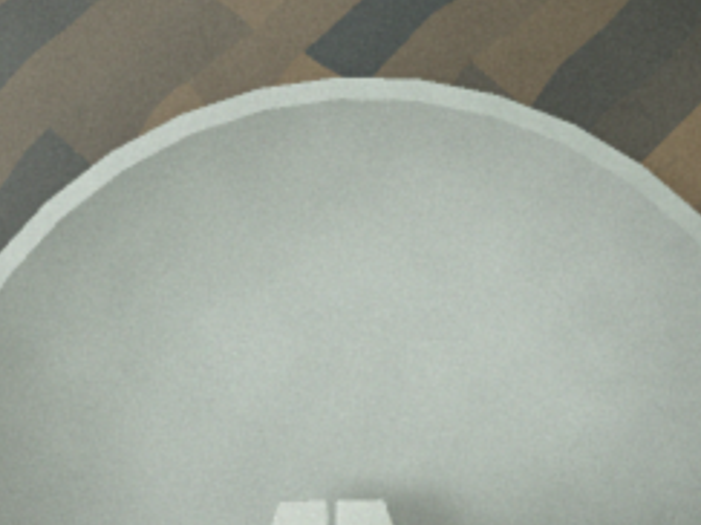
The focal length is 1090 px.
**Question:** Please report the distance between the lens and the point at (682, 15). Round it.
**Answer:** Relative to the camera, the point at (682, 15) sits at a depth of 0.18m.

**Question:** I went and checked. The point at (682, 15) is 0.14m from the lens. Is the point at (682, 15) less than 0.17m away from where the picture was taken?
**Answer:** yes

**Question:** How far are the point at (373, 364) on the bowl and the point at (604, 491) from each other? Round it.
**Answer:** The vector from the point at (373, 364) on the bowl to the point at (604, 491) has a length of 0.03m.

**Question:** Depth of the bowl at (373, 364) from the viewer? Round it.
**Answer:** The bowl at (373, 364) sits 0.13m from the camera.

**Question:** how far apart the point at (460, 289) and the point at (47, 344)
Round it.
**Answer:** Between the point at (460, 289) and the point at (47, 344), the distance is 0.05m.

